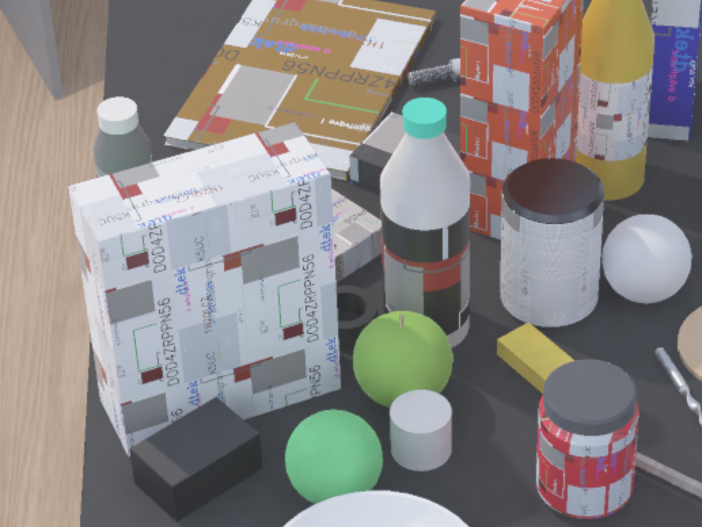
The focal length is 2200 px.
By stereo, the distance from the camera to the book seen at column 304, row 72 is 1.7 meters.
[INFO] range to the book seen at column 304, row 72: 1.7 meters
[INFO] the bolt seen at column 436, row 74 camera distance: 1.7 meters
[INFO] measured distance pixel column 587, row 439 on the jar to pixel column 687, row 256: 0.2 meters
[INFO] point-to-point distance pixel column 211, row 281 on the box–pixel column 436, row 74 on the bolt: 0.4 meters
